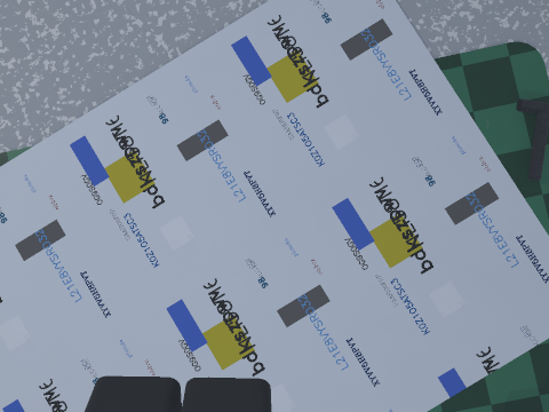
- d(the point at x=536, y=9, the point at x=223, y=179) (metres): 0.175
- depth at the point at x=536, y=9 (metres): 0.259
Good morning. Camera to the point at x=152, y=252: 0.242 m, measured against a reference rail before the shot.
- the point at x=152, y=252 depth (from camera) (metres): 0.242
